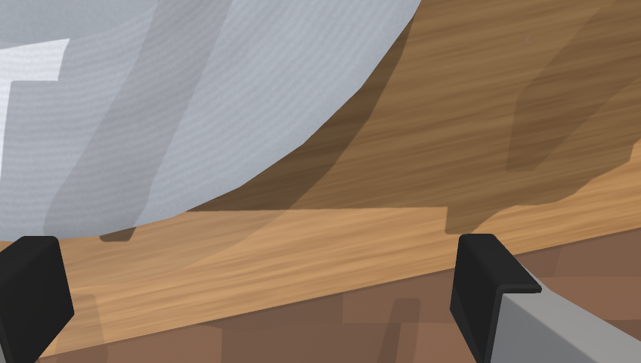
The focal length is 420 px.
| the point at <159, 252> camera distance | 11.5cm. |
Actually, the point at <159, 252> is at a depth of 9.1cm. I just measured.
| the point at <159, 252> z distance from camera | 9.1cm. |
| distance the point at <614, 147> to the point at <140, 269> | 10.5cm. |
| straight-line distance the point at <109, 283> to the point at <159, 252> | 1.4cm. |
